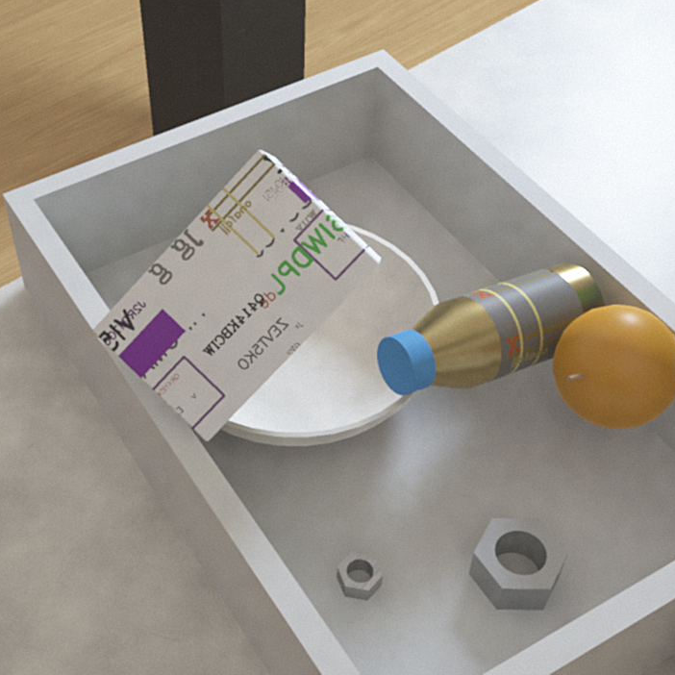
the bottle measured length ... 12.4 cm
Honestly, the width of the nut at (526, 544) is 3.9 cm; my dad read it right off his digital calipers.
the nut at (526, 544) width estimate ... 3.9 cm
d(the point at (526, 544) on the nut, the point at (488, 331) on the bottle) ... 10.6 cm
